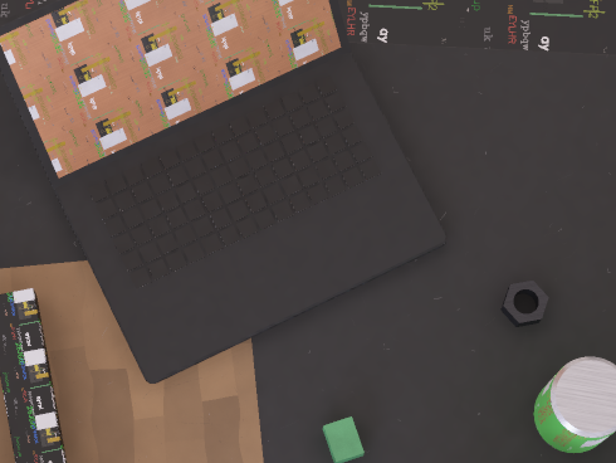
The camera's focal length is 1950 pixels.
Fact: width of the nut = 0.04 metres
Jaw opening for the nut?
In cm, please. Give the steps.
True span = 4.0 cm (your figure)
So the width is 4.0 cm.
